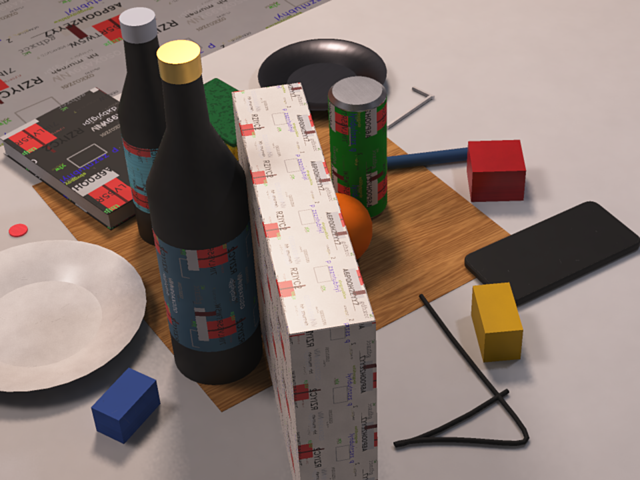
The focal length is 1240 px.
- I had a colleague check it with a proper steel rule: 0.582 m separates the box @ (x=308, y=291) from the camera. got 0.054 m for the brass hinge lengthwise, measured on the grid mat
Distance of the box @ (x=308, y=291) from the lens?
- 0.582 m
